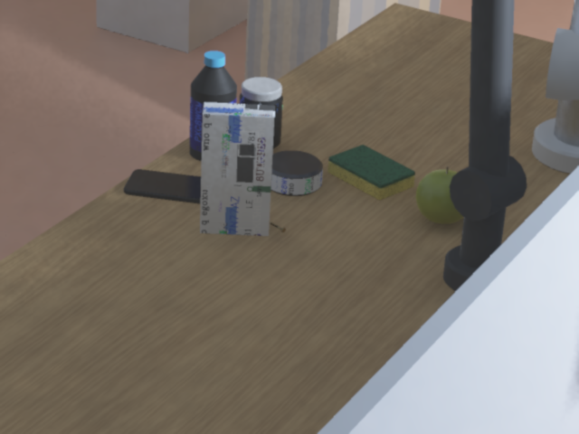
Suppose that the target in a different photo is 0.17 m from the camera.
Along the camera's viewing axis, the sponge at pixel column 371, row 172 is 2.31 m out.
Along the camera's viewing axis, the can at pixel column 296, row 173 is 2.28 m out.
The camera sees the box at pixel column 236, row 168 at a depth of 2.14 m.
